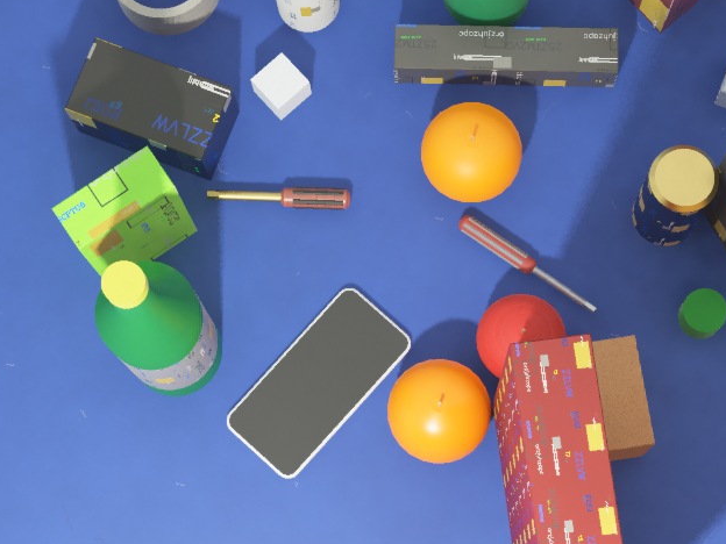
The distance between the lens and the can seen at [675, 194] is 1.52 m.
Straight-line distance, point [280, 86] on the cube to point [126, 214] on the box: 0.21 m.
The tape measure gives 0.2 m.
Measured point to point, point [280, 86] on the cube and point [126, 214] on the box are 0.2 m apart.
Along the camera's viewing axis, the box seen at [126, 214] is 1.4 m out.
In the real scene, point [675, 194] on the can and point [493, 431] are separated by 0.24 m, point to point.
